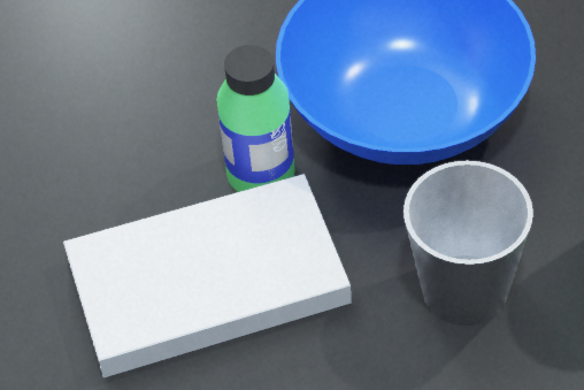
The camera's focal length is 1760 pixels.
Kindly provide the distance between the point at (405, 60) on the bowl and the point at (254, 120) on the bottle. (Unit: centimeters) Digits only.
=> 16.3
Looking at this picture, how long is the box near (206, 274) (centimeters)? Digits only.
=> 15.6
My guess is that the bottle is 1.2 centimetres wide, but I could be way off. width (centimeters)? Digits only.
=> 4.2
